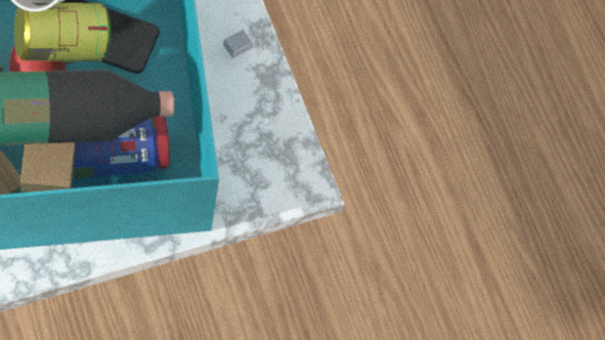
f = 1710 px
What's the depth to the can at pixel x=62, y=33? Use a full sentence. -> The range from the camera to the can at pixel x=62, y=33 is 7 feet.
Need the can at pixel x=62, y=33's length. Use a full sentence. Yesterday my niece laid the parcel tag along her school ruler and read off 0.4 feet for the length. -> Along its longest axis, the can at pixel x=62, y=33 measures 0.4 feet.
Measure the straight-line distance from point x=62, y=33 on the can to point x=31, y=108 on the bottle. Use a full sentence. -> Going straight from point x=62, y=33 on the can to point x=31, y=108 on the bottle covers 0.5 feet.
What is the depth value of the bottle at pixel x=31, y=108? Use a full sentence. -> In camera coordinates, the bottle at pixel x=31, y=108 has a depth of 6.6 feet.
